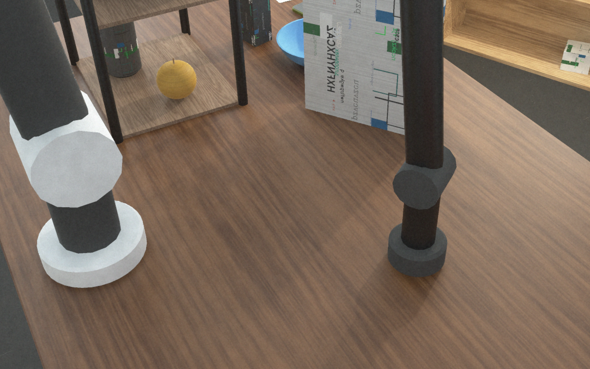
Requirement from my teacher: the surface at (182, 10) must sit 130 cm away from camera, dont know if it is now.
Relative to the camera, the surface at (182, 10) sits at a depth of 133.9 cm.
